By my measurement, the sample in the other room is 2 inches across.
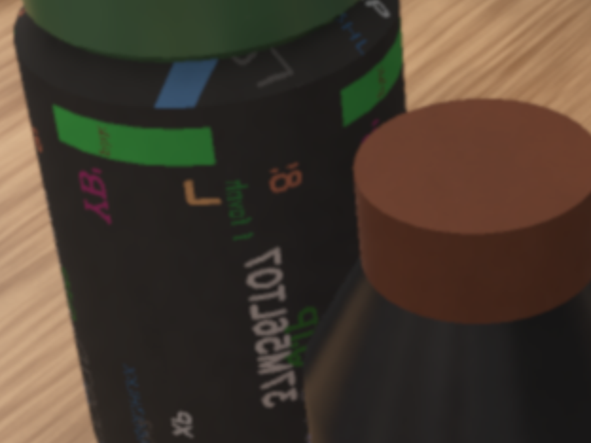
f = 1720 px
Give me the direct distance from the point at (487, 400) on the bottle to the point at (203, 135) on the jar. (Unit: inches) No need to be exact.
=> 3 inches
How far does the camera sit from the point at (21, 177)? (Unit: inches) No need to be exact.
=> 16 inches
